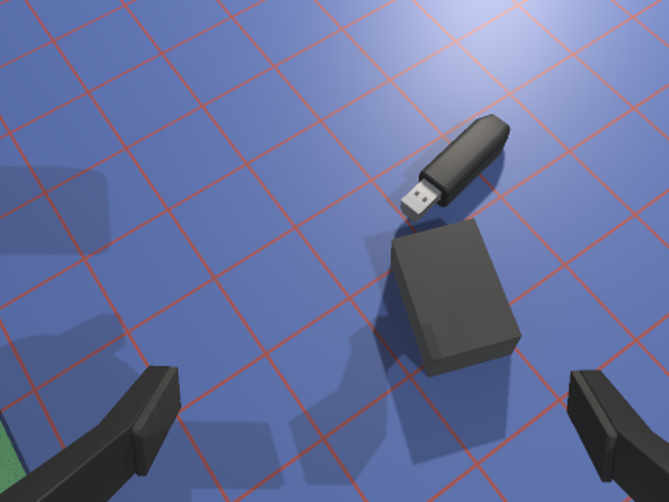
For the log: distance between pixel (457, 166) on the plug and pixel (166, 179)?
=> about 104mm
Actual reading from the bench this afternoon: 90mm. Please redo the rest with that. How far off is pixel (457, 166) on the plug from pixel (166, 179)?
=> 90mm
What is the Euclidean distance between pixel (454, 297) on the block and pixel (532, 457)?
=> about 45mm
